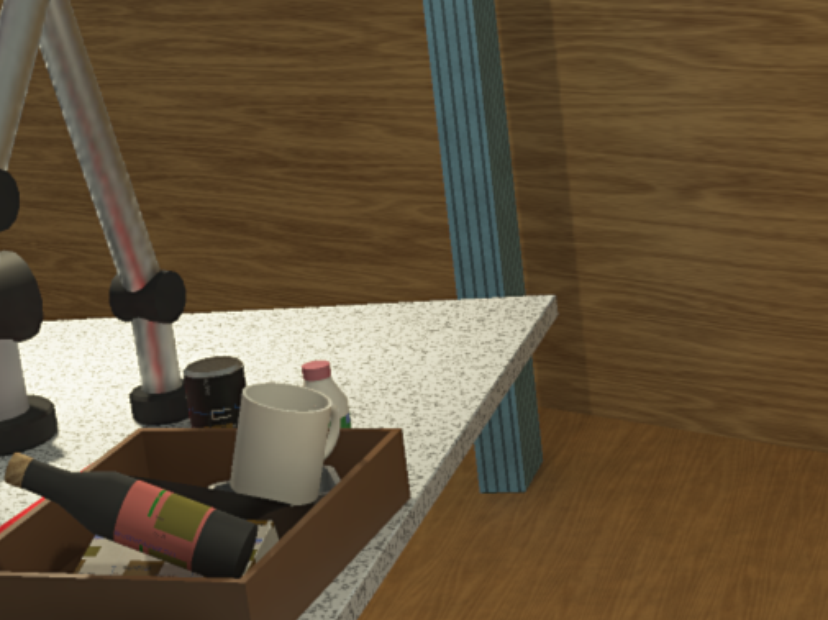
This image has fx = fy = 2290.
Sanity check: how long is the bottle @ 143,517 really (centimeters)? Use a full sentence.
The span of the bottle @ 143,517 along its longest direction is 24 cm.
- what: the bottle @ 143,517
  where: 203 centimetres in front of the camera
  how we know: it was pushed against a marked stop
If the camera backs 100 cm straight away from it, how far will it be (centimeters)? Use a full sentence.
That would be 303 cm.
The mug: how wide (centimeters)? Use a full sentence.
In reality, the mug is 9 cm wide.
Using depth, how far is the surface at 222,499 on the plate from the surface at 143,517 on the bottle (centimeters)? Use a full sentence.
The vector from the surface at 222,499 on the plate to the surface at 143,517 on the bottle has a length of 11 cm.
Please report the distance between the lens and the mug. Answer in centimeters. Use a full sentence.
Along the camera's viewing axis, the mug is 216 cm out.
